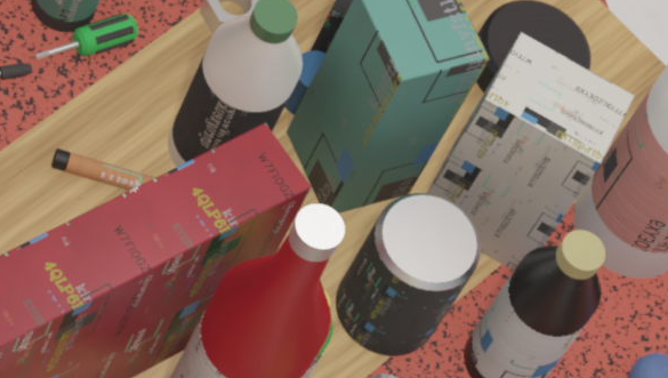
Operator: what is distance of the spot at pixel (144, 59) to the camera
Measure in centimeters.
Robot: 230 cm
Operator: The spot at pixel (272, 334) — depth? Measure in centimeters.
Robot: 198 cm
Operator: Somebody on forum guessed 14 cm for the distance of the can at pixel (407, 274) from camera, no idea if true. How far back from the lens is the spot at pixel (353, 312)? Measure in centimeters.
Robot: 221 cm
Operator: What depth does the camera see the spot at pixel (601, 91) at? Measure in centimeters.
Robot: 218 cm
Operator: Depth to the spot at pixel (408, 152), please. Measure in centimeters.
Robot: 223 cm
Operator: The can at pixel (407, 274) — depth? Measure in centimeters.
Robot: 214 cm
